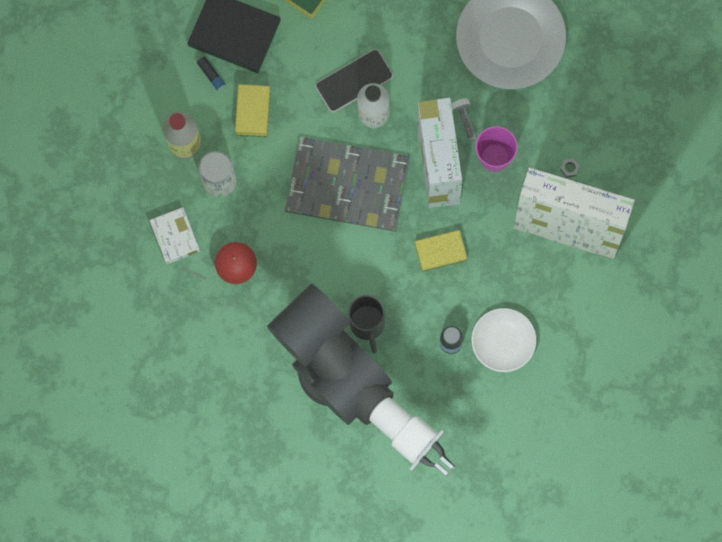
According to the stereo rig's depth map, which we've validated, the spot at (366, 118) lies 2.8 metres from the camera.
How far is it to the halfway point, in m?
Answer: That comes to 1.4 metres.
